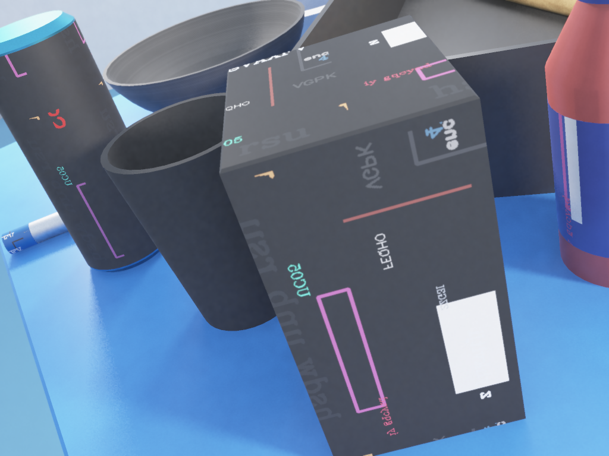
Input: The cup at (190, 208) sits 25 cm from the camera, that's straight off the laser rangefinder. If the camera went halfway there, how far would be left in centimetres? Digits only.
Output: 12.5
